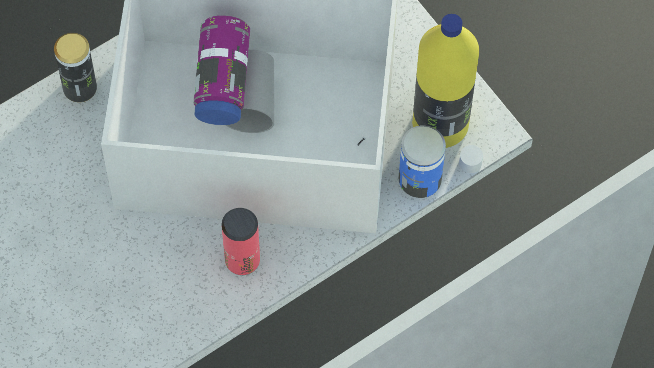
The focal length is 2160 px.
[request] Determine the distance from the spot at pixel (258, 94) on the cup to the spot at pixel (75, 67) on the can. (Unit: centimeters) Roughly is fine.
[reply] 28 centimeters
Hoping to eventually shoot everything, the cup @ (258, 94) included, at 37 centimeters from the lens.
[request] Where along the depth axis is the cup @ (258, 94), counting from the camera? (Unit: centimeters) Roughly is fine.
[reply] 328 centimeters
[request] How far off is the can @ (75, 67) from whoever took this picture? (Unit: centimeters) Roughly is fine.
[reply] 326 centimeters
